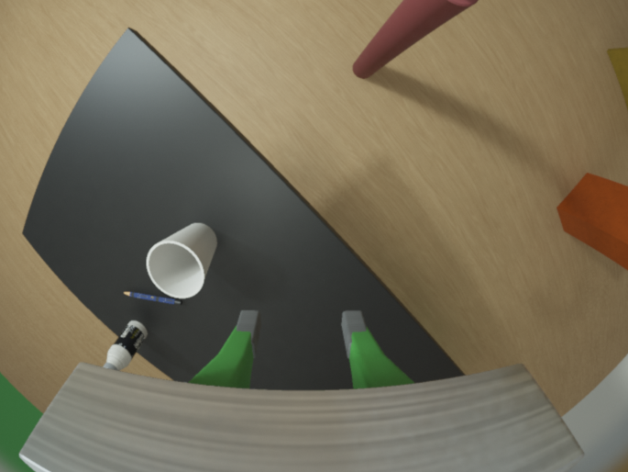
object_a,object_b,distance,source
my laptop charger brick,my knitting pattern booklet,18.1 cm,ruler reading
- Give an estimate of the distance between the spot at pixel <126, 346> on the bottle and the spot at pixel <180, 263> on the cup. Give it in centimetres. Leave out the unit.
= 22.9
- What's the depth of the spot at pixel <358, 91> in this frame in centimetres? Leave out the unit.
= 110.2
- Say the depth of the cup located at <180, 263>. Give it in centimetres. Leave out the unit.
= 42.6
